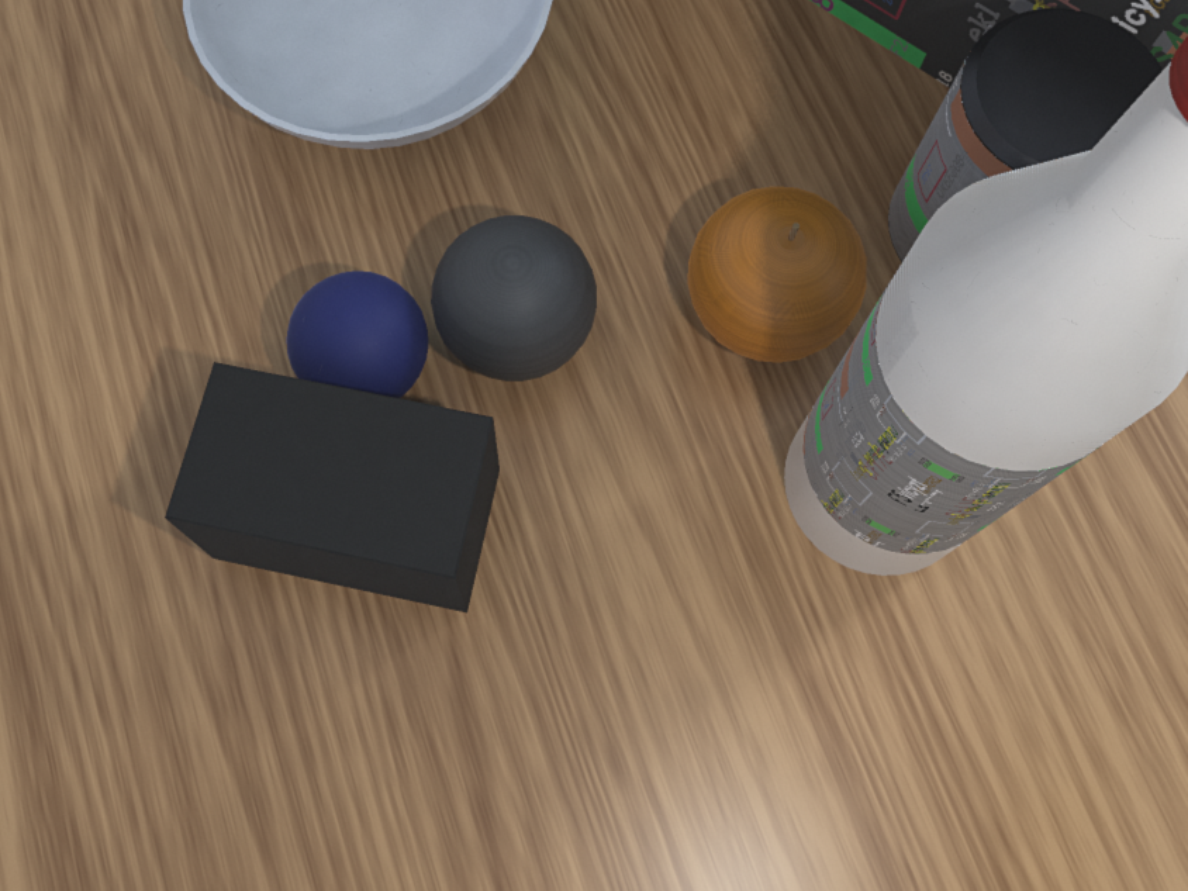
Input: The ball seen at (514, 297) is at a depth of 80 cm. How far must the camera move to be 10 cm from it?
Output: Going by the figure you gave, it's 70 cm.
